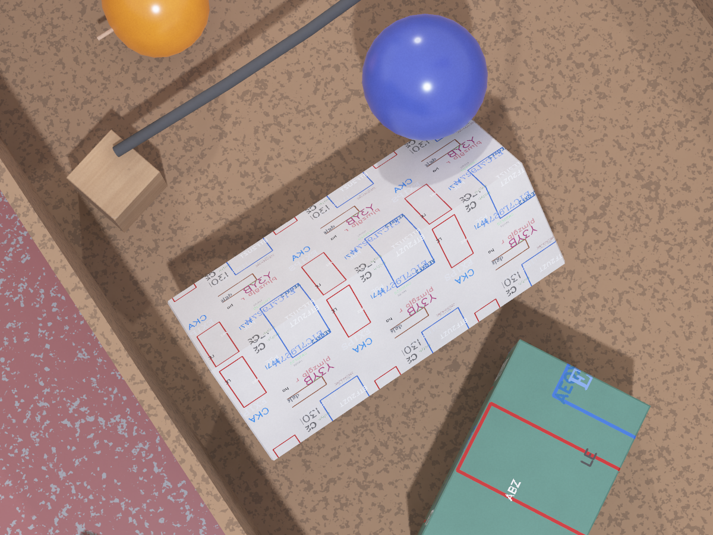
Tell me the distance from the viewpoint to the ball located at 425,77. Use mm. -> 789 millimeters from the camera.
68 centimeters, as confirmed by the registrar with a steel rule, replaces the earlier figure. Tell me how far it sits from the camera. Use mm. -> It's 680 millimeters away.
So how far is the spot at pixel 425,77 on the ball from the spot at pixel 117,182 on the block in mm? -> Straight line: 163 millimeters.
